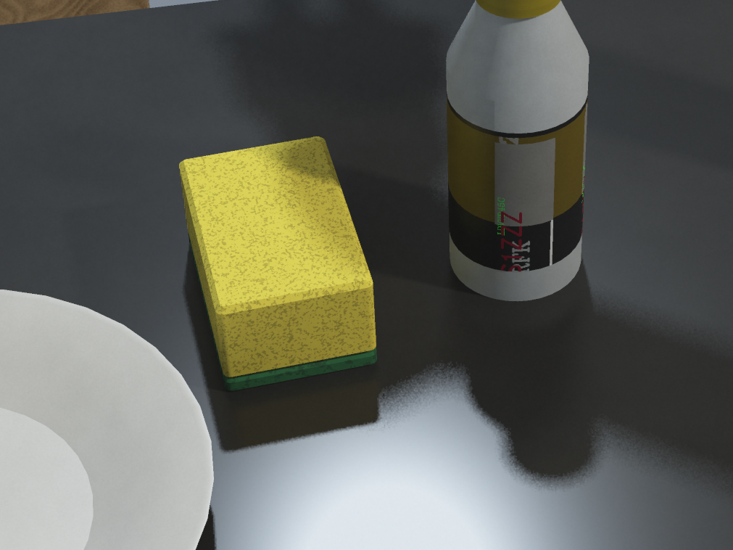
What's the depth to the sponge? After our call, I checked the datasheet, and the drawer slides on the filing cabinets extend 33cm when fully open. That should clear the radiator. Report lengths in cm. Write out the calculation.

Actual span ≈ 5.9 cm
Opposite edges: (198, 277), (360, 246)
Apparent span = √((360 - 198)² + (277 - 246)²) = 165 px
Focal length ≈ 2030 px
Depth = focal length × actual span / apparent span = 2030 × 5.9 / 165 = 72.6 cm
